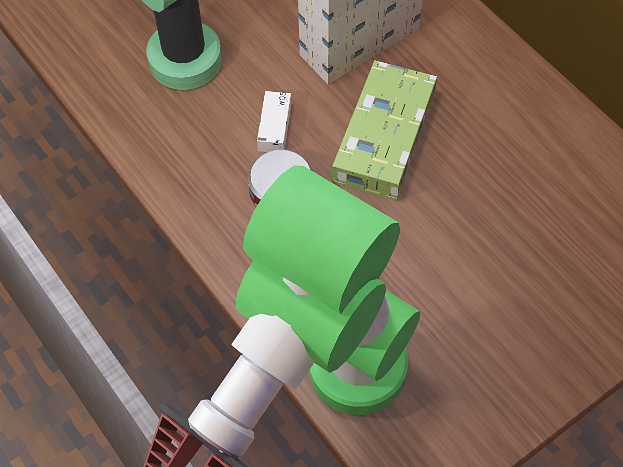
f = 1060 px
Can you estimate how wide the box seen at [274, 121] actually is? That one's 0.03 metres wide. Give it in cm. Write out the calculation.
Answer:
Real size = 3.0 cm (from the question)
There's nothing to calculate: the width is 3.0 cm.
